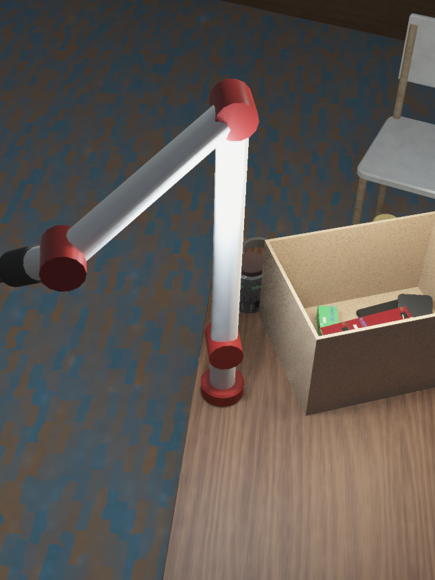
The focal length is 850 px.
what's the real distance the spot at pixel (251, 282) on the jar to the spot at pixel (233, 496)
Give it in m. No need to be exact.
Approx. 0.5m
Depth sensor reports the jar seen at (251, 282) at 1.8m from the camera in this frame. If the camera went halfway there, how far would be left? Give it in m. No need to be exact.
0.9m
